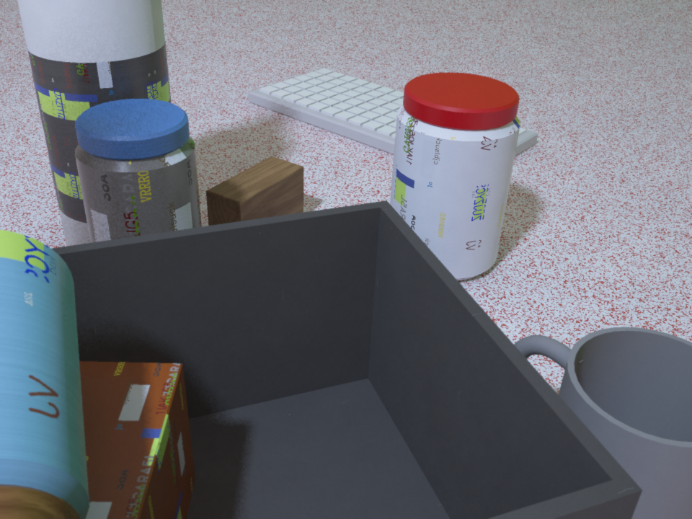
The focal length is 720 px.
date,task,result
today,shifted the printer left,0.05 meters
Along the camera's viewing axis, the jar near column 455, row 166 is 0.476 meters out.
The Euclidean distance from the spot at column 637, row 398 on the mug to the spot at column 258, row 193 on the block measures 0.297 meters.
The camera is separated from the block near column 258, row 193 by 0.535 meters.
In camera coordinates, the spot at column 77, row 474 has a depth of 0.216 meters.
